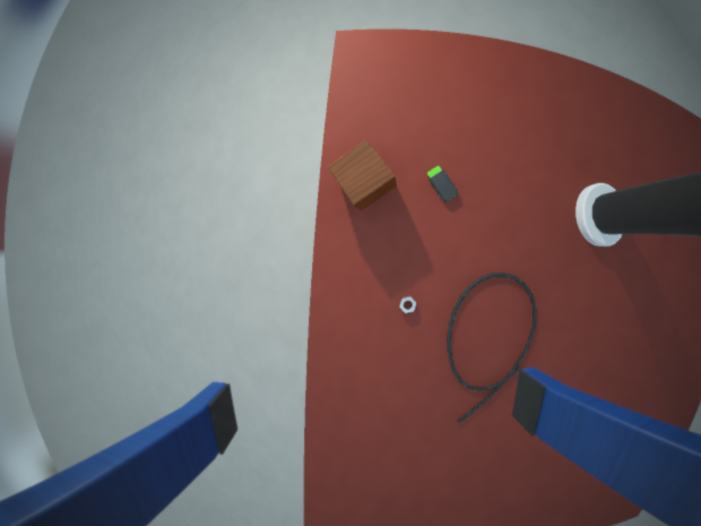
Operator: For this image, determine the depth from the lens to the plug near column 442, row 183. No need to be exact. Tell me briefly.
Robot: Its depth is about 14 in.
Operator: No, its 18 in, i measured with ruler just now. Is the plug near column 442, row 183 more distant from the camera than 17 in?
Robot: Yes
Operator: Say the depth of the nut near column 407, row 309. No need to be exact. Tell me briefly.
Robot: 19 in from the camera.
